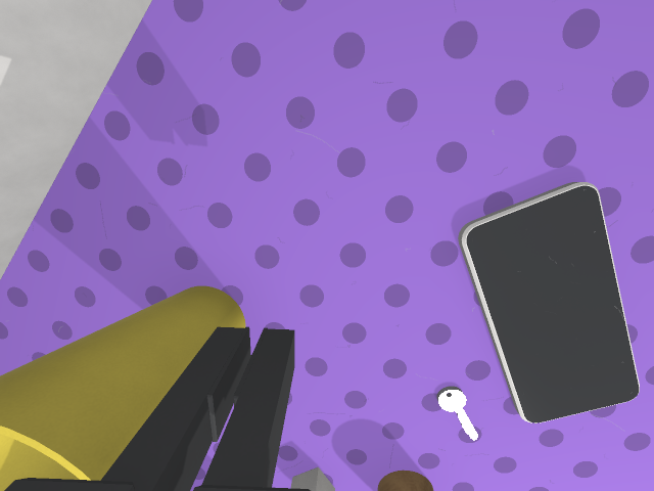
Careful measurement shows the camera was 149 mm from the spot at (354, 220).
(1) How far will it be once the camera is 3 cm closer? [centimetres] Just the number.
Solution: 11.9
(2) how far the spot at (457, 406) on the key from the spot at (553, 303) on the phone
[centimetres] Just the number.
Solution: 9.3
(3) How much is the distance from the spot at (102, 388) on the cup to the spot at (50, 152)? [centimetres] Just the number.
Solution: 45.6
